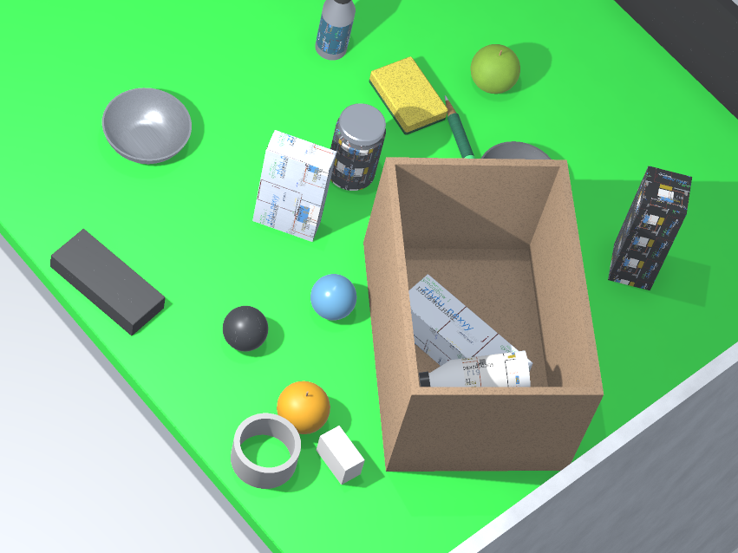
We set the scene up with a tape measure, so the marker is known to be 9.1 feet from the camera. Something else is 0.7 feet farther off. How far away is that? 9.8 feet.
